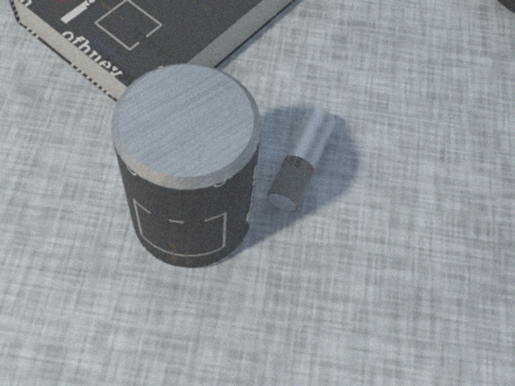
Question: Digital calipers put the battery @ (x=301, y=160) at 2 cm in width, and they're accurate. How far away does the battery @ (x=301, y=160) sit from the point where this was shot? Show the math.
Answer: Actual size = 2.0 cm (from the question)
Edge pixels: (287, 153), (315, 166)
Size in pixels = √((315 − 287)² + (166 − 153)²) = 31 px
Focal length ≈ 690 px
Depth = focal length × actual size ÷ size in pixels = 690 × 2.0 ÷ 31 = 44.5 cm
